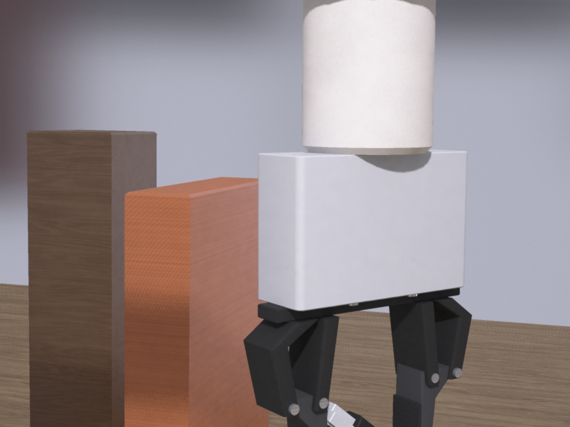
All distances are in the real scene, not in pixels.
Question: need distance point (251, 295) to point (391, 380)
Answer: Approximately 198.4 cm.

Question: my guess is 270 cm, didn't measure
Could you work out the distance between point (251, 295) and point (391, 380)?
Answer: Approximately 198.4 cm.

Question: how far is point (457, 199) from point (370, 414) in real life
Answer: Approximately 270.1 cm.

